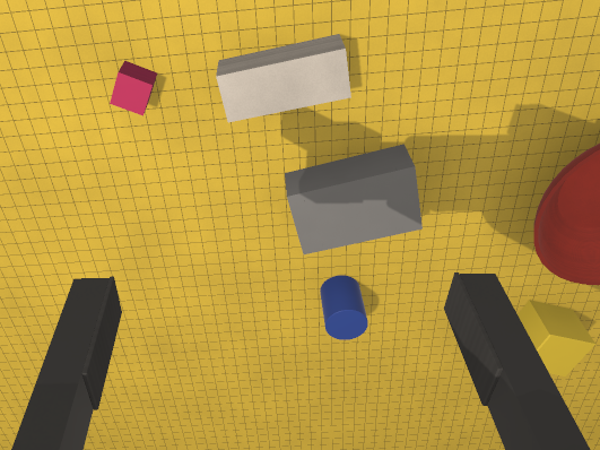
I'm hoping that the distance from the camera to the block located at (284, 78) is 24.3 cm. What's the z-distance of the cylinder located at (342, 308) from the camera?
around 40.6 cm

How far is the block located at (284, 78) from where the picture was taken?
around 31.2 cm

